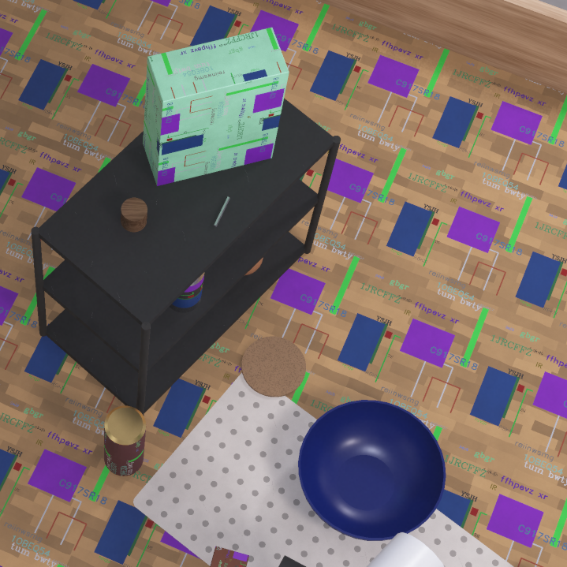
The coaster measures 0.09 metres across.
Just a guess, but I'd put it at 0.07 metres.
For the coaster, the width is 0.09 metres.
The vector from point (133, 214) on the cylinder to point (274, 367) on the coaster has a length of 0.4 metres.
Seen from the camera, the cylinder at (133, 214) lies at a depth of 1.95 metres.
